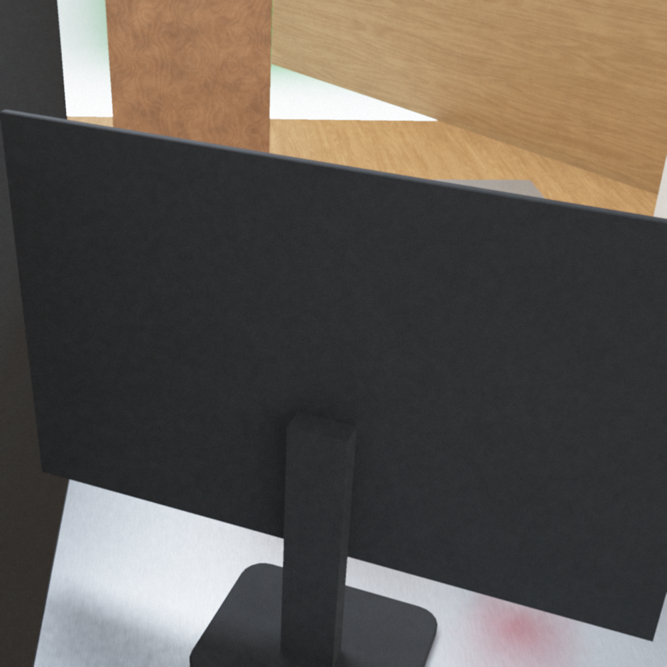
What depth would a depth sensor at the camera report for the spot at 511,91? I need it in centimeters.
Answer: It's about 532 centimeters away.
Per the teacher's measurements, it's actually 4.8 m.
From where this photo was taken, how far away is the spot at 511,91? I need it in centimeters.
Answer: Depth: 480 centimeters.
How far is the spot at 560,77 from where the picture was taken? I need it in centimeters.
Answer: That's 457.3 centimeters.
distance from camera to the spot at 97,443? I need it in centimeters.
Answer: 88.2 centimeters.
